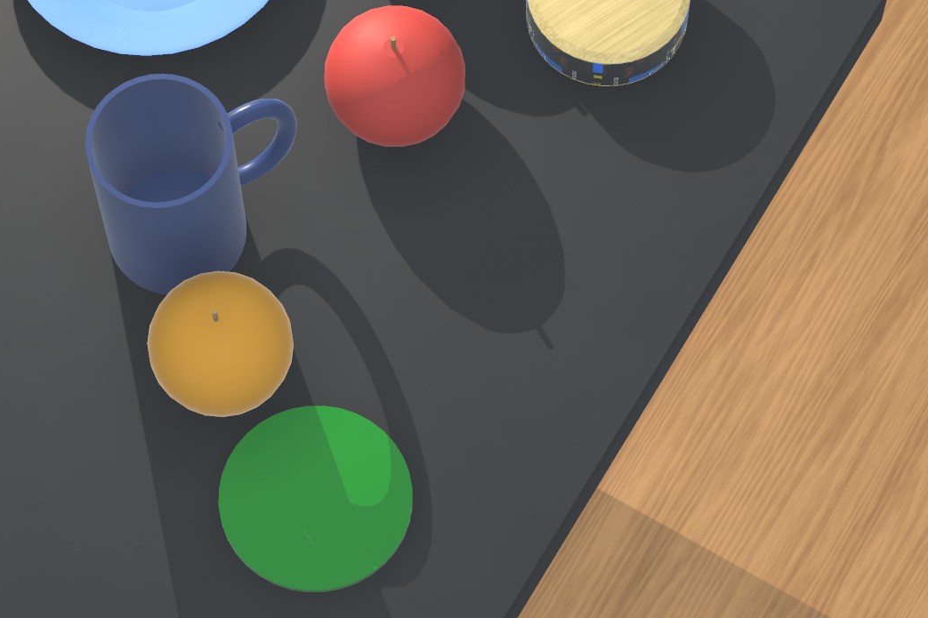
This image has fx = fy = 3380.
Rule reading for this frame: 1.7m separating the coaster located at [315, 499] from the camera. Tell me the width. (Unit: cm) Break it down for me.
Distance ≈ 170.0 cm (from the question)
Endpoints: (219, 498), (412, 498)
Apparent size = 412 - 219 = 193 px
Actual size = distance · apparent size / focal length = 170.0 · 193 / 3380 = 9.7 cm
